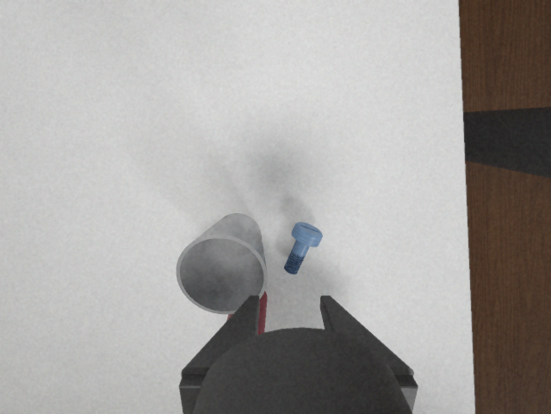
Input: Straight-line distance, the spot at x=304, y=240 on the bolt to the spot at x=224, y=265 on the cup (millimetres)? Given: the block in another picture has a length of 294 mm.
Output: roughly 87 mm
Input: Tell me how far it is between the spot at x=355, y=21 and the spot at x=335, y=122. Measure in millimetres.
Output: The distance is about 81 mm.
